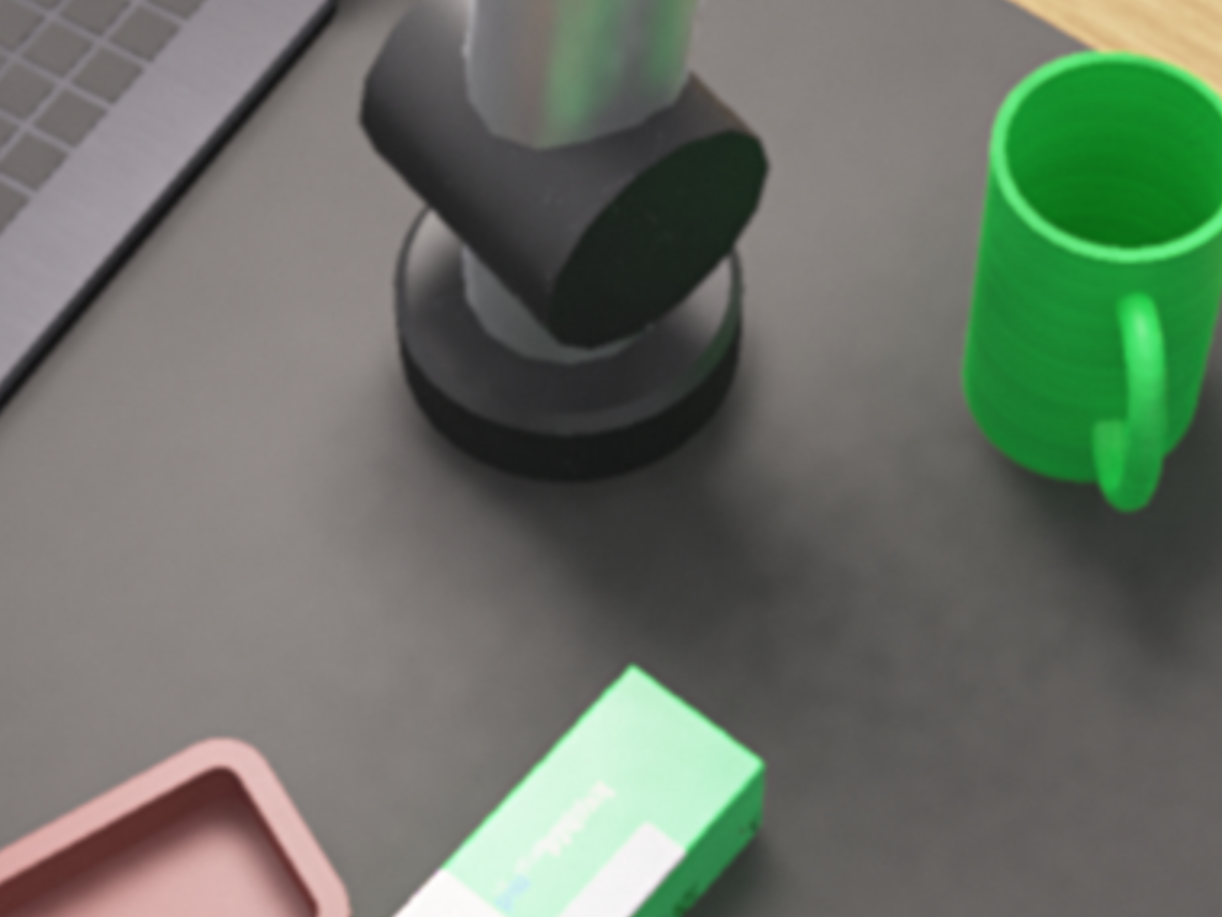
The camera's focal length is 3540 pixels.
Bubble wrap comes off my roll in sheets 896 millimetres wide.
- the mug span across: 66 millimetres.
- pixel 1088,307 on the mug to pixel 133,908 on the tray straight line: 299 millimetres.
